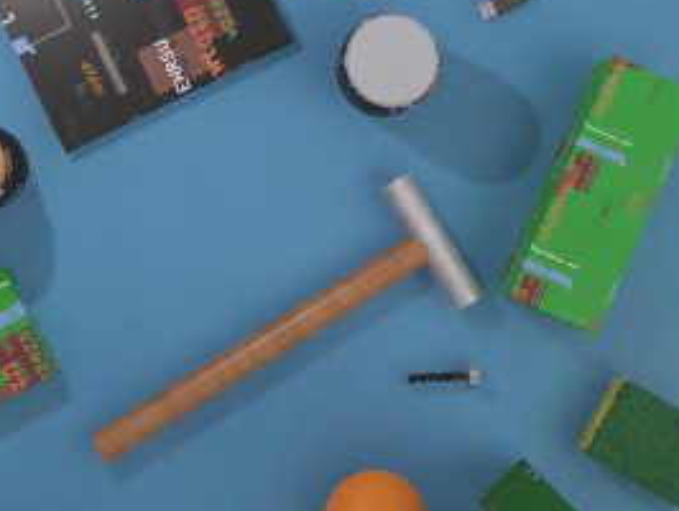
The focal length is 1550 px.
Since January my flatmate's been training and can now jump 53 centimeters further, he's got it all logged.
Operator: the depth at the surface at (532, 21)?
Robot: 121.8 centimeters
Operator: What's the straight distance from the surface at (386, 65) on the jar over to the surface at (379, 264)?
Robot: 16.4 centimeters
